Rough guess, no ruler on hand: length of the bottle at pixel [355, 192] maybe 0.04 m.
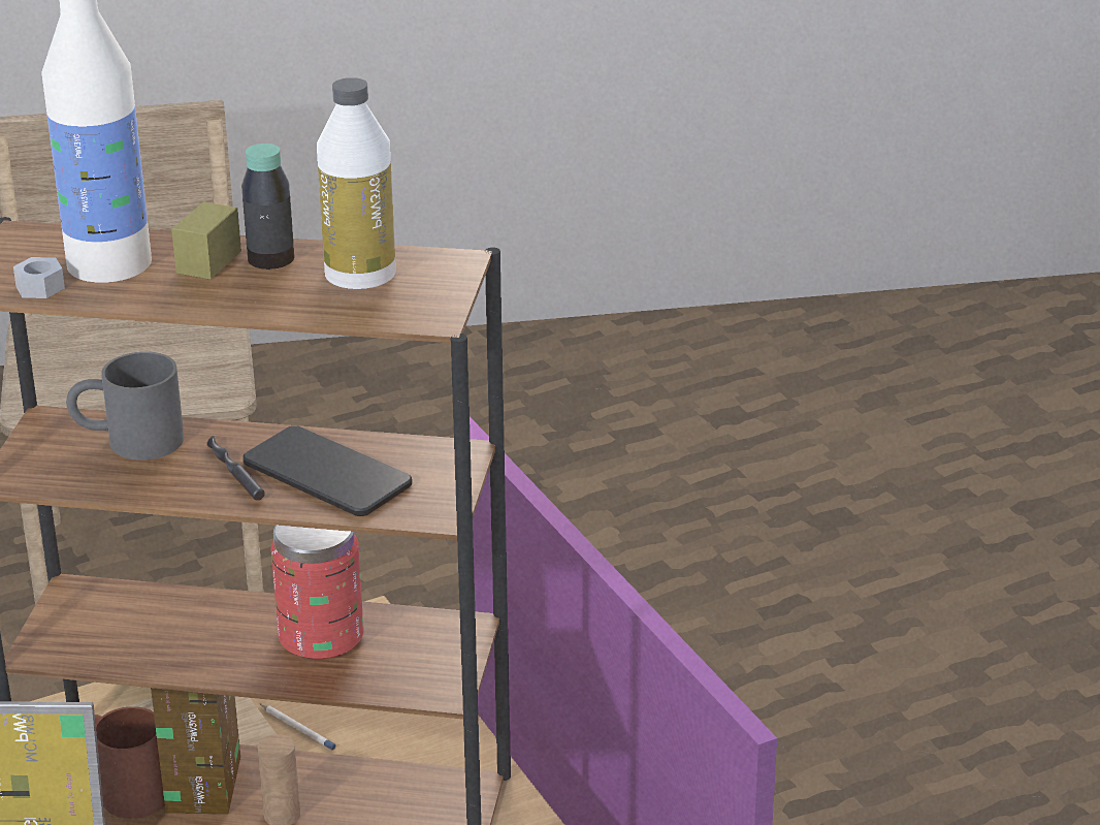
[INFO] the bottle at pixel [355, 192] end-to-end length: 0.19 m
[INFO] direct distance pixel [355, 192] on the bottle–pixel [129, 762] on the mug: 0.67 m
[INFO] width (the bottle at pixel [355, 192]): 0.06 m
